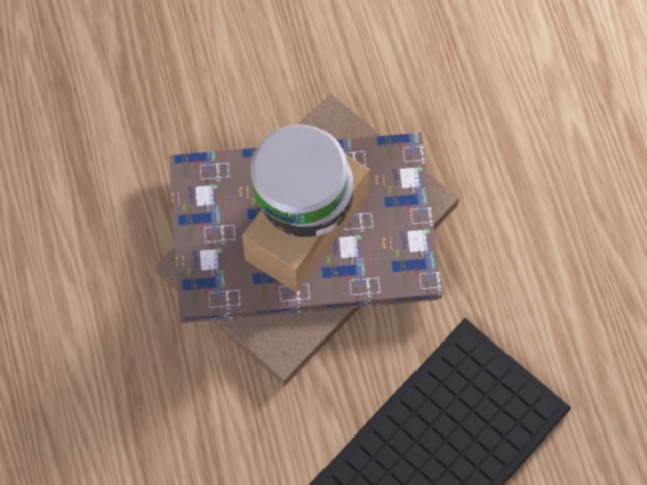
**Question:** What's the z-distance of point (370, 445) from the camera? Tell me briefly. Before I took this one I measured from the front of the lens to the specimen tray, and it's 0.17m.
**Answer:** Somewhere near 1.43m.

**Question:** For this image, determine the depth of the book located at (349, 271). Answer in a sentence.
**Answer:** It's 1.47m away.

